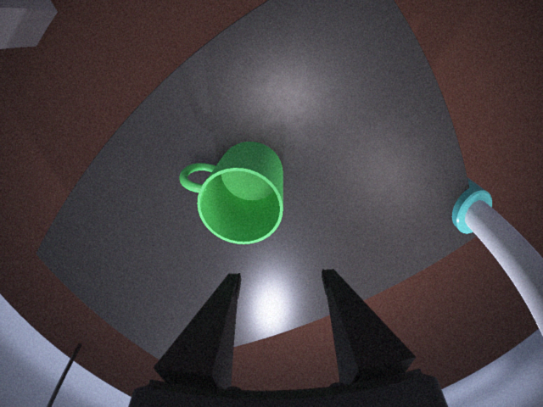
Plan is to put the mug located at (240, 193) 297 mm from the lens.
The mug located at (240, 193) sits 367 mm from the camera.
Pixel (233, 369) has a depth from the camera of 1888 mm.
